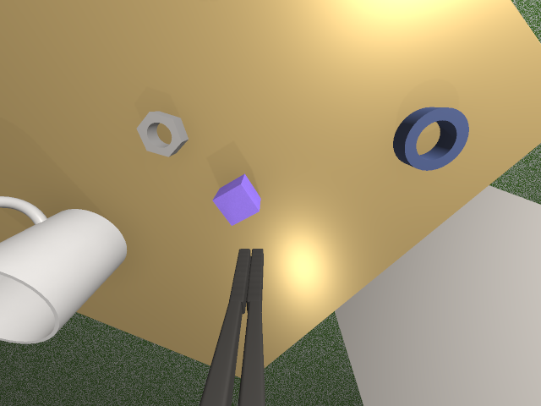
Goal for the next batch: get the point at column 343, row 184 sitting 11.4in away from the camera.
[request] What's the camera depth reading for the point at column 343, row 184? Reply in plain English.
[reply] Around 8.4in.
